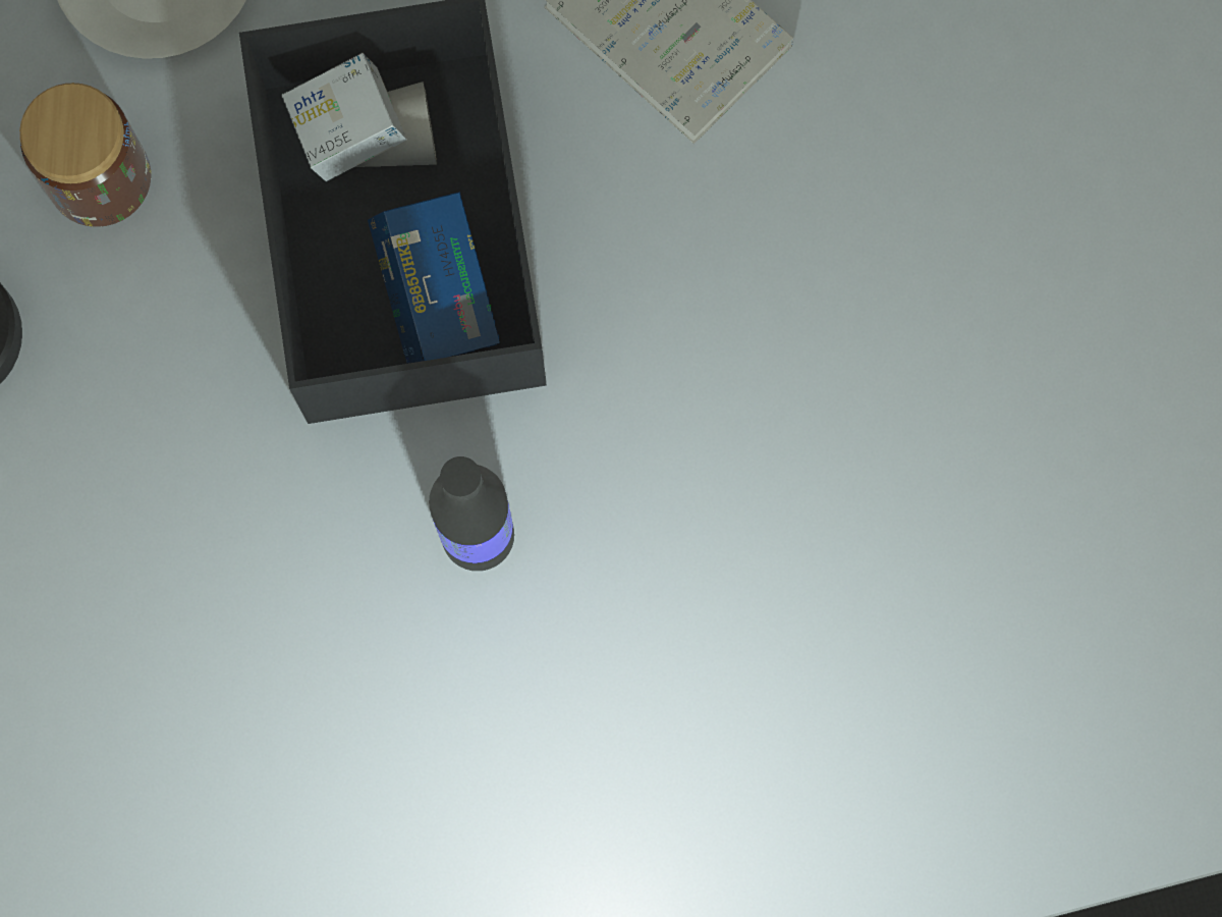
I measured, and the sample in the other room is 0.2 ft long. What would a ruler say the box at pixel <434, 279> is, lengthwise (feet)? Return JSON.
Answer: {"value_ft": 0.4}
